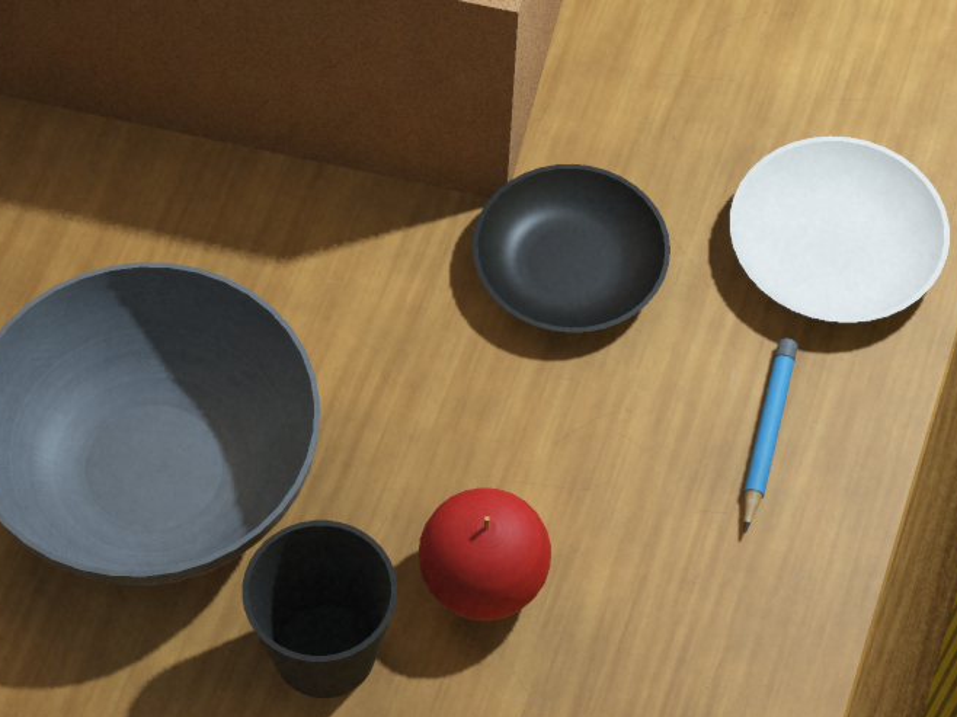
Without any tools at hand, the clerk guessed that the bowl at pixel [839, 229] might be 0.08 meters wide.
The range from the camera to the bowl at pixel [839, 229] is 1.34 meters.
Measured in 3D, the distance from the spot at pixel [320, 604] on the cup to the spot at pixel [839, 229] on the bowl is 0.37 meters.
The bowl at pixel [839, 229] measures 0.12 meters across.
